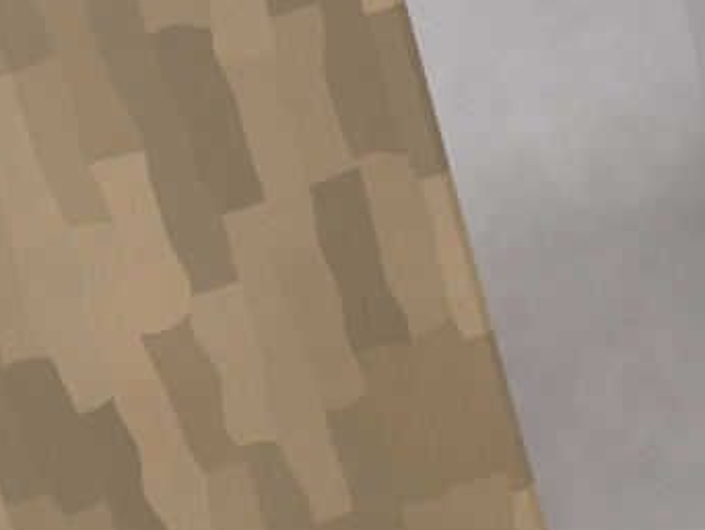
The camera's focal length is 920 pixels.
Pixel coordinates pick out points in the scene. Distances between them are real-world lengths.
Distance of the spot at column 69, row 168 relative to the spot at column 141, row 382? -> 42 mm
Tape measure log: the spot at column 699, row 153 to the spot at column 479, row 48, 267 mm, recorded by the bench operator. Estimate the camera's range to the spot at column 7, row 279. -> 175 mm
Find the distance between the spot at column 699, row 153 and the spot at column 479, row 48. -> 267 mm
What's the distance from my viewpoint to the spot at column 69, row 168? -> 173 mm
